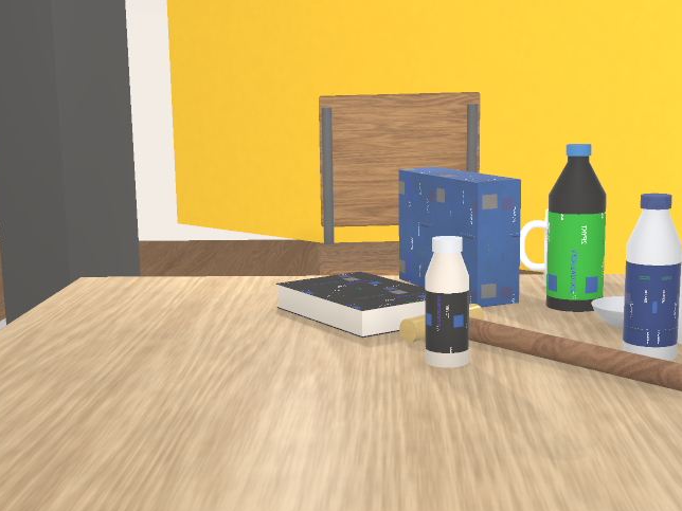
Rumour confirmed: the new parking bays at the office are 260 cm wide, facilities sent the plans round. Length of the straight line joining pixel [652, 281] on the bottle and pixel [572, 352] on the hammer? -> 10.8 cm
